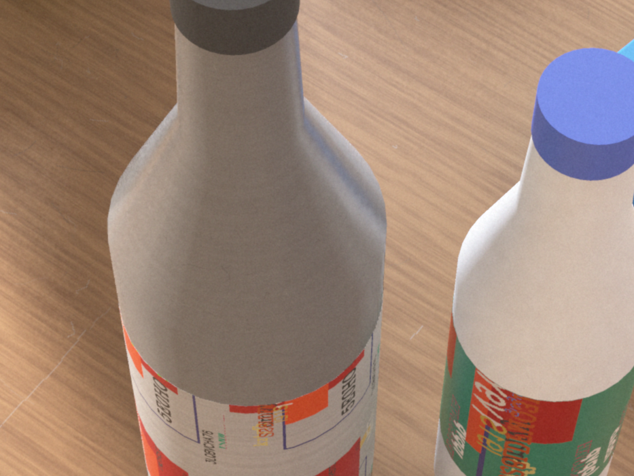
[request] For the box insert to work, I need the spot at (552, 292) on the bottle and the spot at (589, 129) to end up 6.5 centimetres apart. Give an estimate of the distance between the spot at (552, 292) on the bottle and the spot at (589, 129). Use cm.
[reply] 6.8
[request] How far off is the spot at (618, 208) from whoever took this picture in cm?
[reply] 55.1
